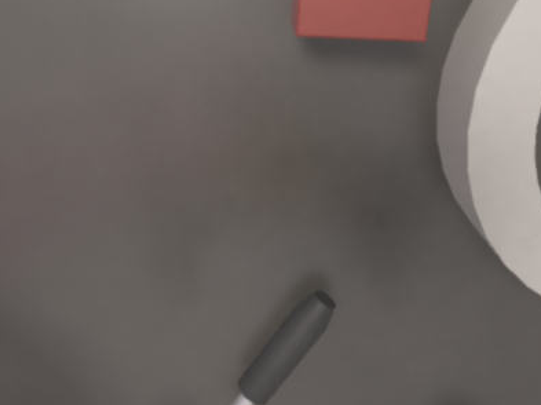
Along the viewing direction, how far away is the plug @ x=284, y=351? 0.16 meters
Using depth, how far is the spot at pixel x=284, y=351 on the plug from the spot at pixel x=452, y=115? 0.08 meters
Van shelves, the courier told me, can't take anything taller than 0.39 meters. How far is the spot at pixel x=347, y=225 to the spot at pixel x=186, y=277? 0.049 meters
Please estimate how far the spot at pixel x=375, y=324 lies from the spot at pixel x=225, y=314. 0.046 meters
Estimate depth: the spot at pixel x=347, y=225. 0.157 meters
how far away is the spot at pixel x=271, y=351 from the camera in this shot 0.163 meters
